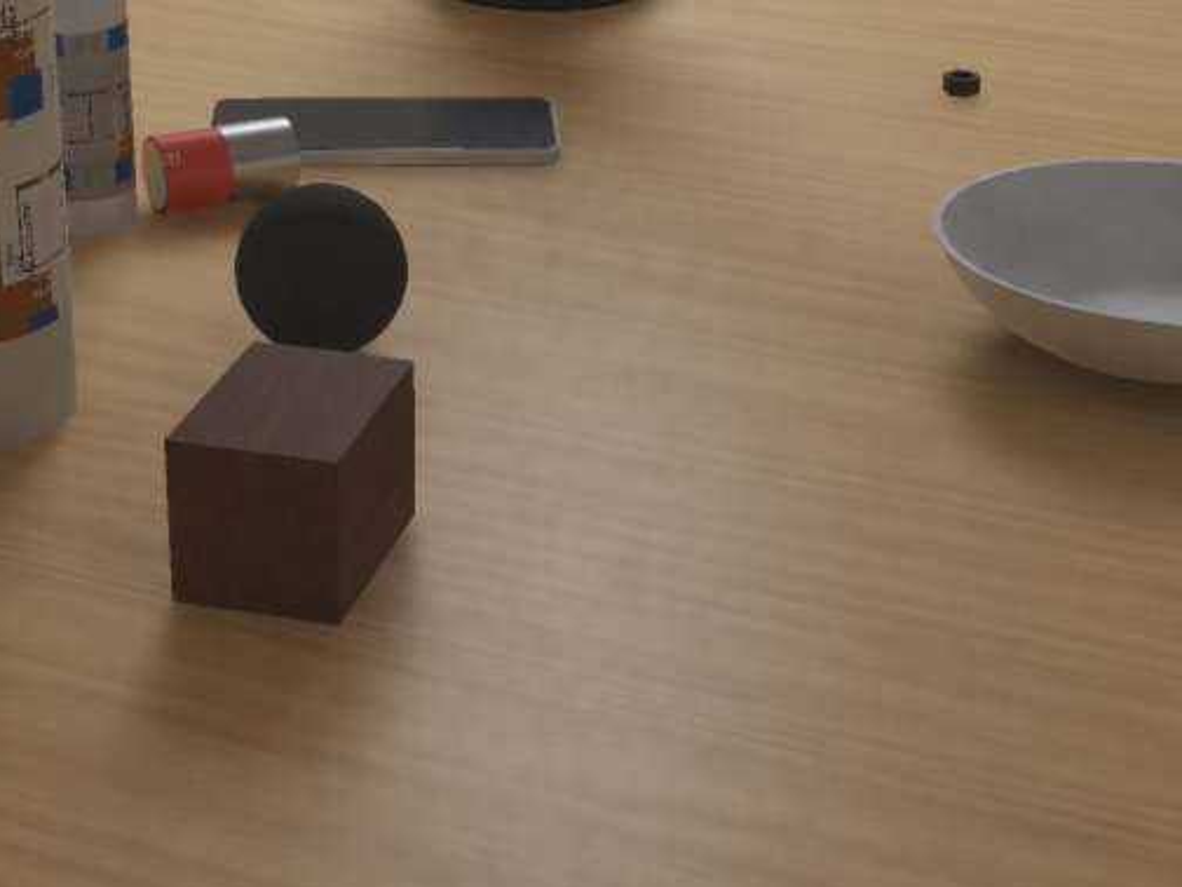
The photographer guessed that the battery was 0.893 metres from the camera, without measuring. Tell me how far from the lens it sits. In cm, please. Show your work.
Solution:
Real span ≈ 3.2 cm
Edges: (216, 128), (227, 203)
Span in pixels = sqrt((227 - 216)^2 + (203 - 128)^2) = 76 px
Focal length ≈ 2630 px
Distance = focal length * real span / span in pixels = 2630 * 3.2 / 76 = 110.7 cm
